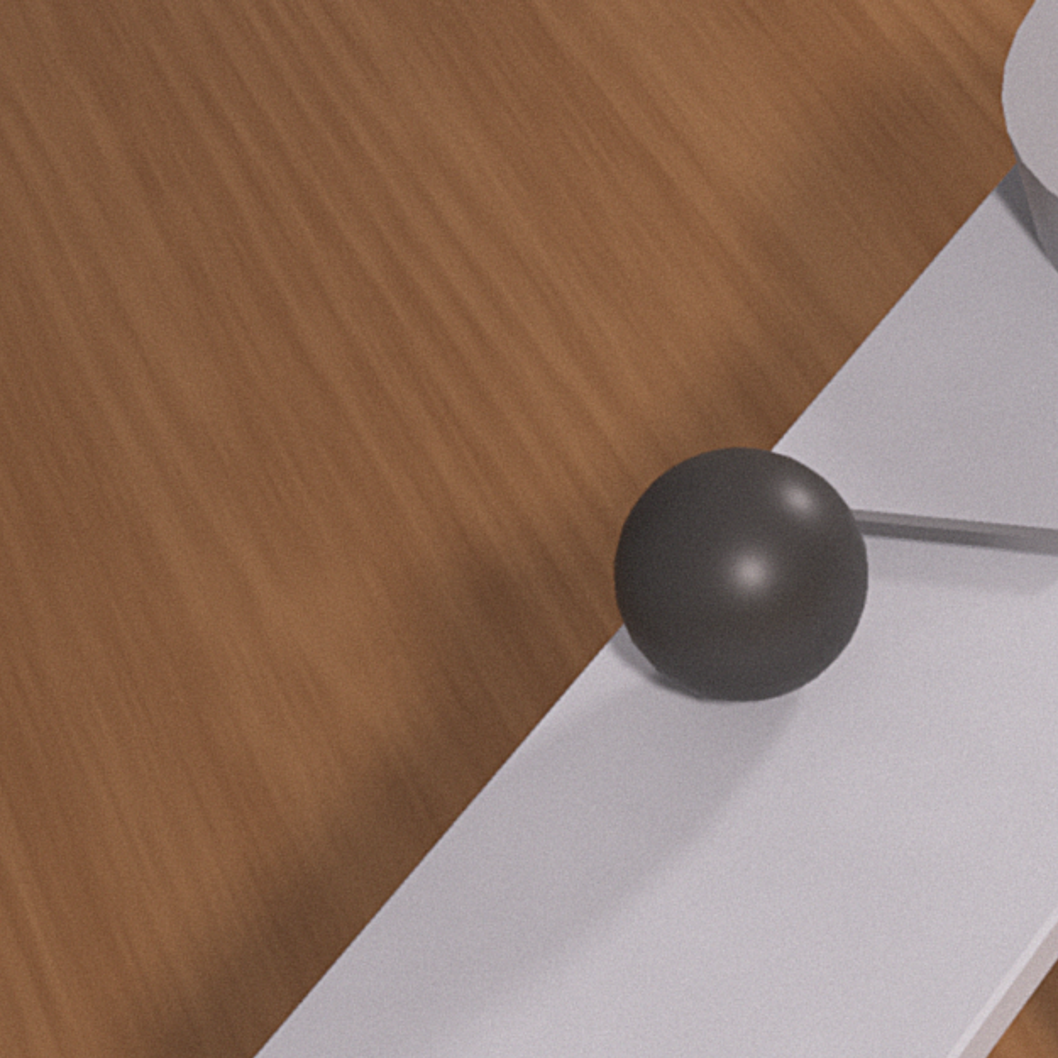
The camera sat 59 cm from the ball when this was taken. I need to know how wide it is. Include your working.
Depth = 59.0 cm (given)
Opposite edges: (650, 484), (830, 664)
Size in the image = sqrt((830 - 650)^2 + (664 - 484)^2) = 255 px
Focal length ≈ 3820 px
Real size = depth * size in the image / focal length = 59.0 * 255 / 3820 = 3.9 cm
